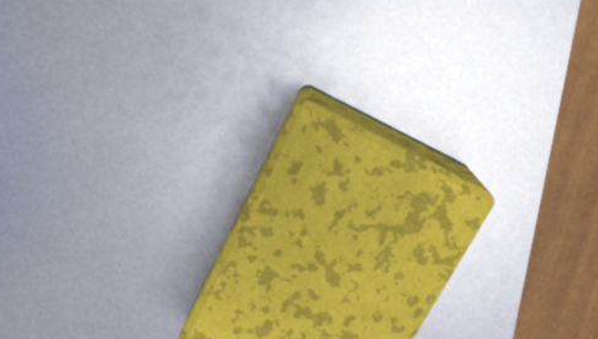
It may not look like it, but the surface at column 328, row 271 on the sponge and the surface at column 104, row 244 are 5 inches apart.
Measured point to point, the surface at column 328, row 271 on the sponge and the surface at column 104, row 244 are 5 inches apart.
